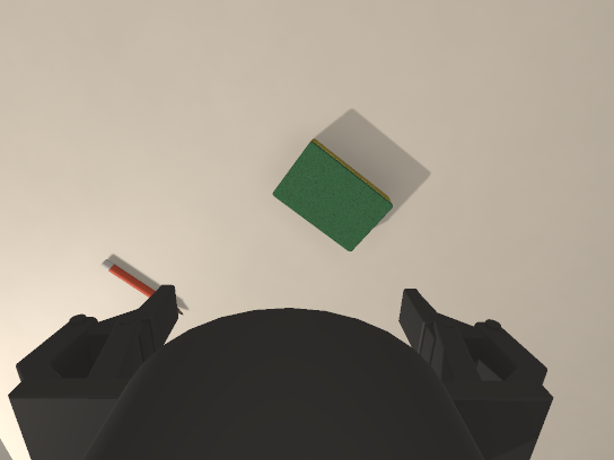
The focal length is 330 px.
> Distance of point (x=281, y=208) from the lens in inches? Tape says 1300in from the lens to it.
It looks closer to 15.6in, so I'd double-check that 1300in.
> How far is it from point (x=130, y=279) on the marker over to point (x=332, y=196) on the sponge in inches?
approximately 12in
